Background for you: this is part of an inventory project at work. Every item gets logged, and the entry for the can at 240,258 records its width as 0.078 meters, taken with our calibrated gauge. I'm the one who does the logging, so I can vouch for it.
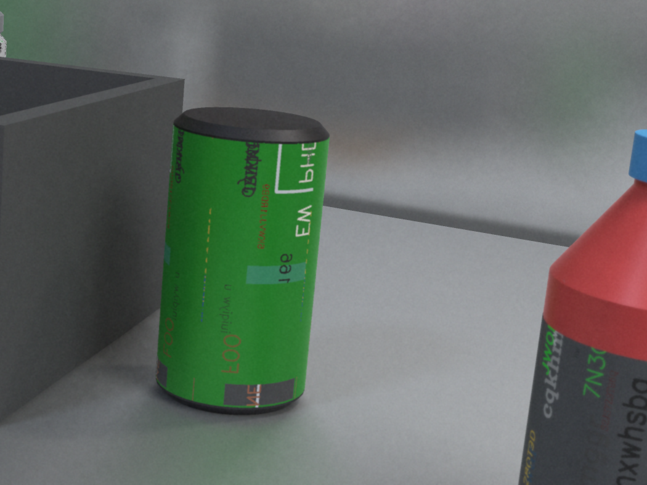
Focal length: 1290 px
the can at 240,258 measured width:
0.078 meters.
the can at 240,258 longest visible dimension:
0.157 meters.
